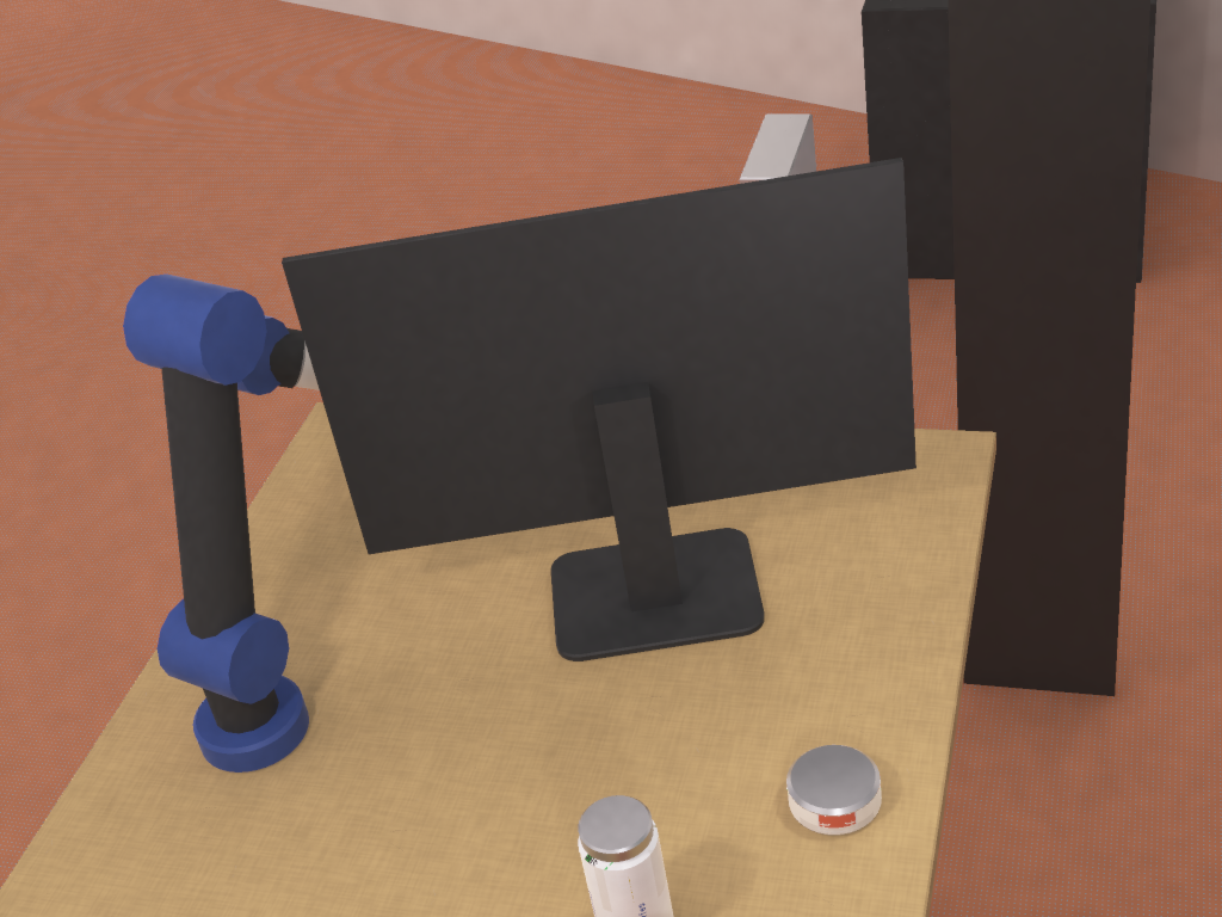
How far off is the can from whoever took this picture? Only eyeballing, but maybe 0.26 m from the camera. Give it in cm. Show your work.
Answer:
Real span: about 8.2 cm
Opposite edges: (788, 793), (880, 786)
Apparent span = sqrt((880 - 788)^2 + (793 - 786)^2) = 92 px
Focal length: about 1720 px
Distance from the camera = focal length * real span / apparent span = 1720 * 8.2 / 92 = 153.3 cm
